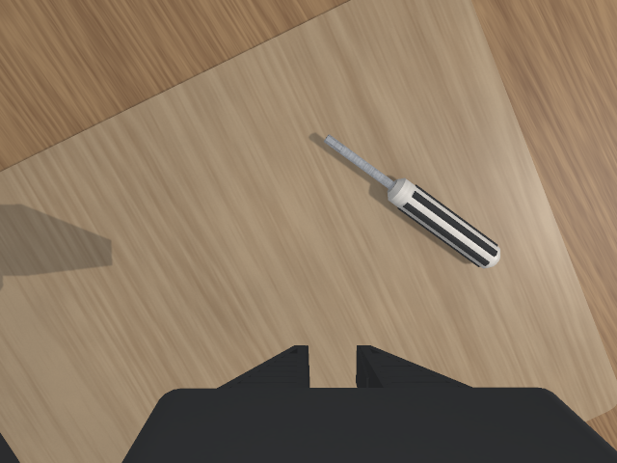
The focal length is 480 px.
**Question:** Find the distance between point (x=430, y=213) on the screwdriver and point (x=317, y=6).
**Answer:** 12.3cm

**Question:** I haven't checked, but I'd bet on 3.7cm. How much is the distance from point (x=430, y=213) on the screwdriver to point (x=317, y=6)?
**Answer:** 12.3cm

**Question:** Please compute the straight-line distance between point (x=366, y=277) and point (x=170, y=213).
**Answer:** 11.5cm

